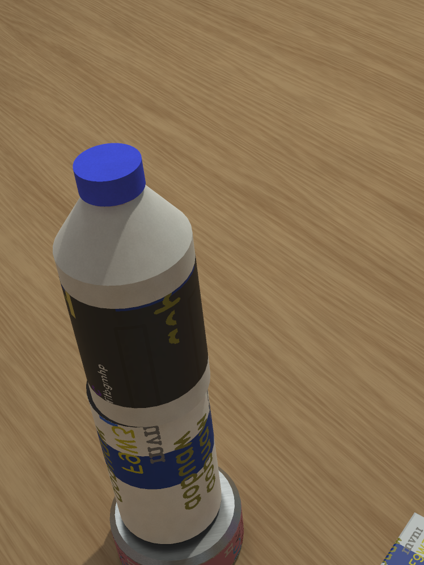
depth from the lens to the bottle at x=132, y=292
36.9 cm.
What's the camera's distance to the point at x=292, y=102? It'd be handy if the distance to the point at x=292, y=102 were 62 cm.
97.4 cm.
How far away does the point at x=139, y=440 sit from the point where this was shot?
44.3 cm.
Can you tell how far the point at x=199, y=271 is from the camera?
76.1 cm.
